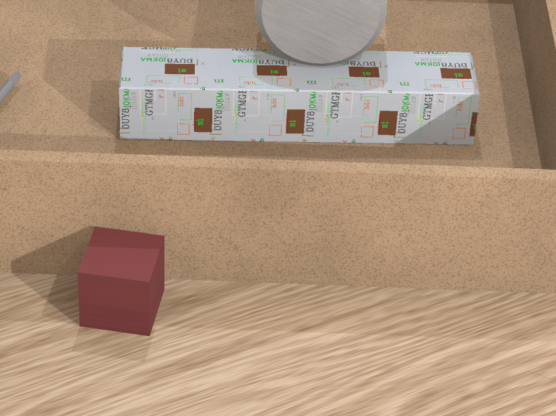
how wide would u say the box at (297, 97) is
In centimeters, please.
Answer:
4.5 cm
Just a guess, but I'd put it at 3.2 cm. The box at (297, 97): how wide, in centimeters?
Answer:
4.5 cm
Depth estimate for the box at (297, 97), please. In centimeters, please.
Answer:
102 cm
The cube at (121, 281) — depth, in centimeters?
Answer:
89.4 cm
